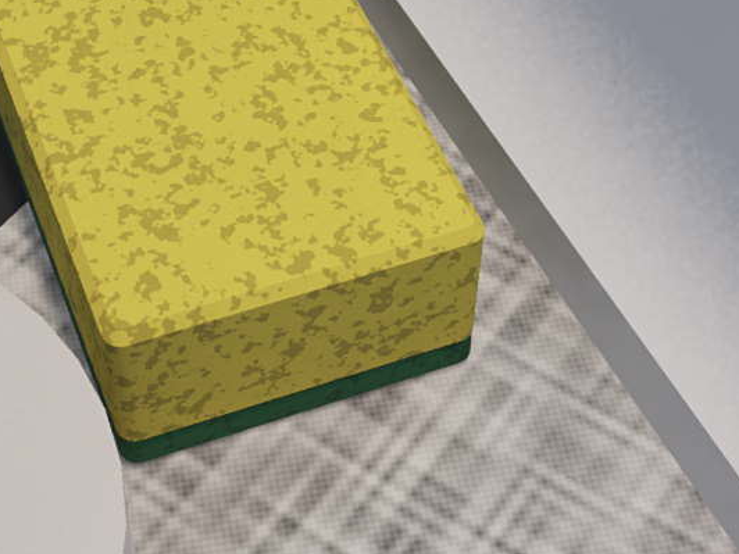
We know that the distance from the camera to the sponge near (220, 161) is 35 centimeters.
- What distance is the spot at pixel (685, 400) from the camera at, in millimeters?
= 348
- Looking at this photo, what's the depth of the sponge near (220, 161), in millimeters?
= 350
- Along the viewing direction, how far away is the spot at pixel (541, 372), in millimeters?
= 374
